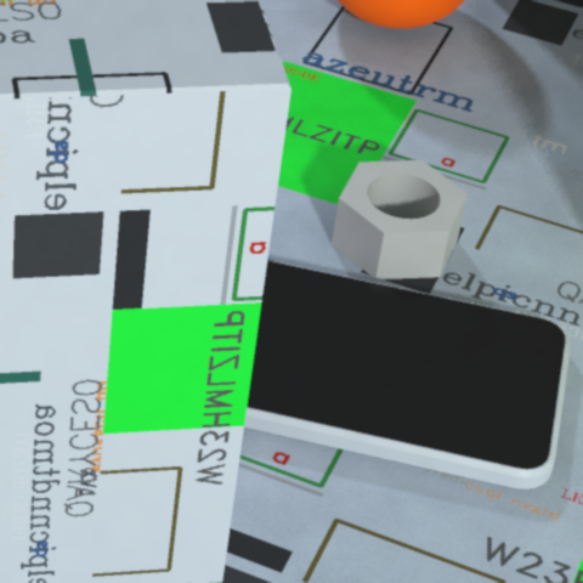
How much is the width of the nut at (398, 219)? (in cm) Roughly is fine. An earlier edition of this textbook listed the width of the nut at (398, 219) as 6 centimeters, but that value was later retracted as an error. 4 centimeters
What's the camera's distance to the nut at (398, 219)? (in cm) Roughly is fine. Looks like 67 centimeters.
